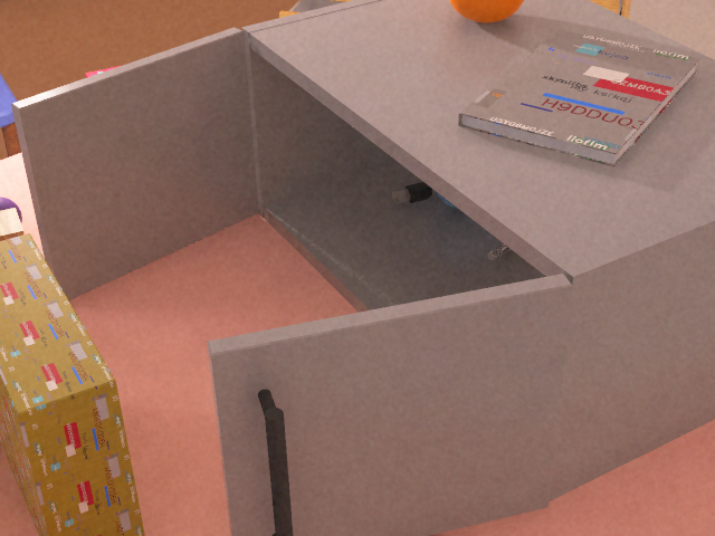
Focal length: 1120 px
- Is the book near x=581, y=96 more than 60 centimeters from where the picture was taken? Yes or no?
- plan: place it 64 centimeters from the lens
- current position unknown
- Yes
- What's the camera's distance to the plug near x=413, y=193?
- 112.6 centimeters
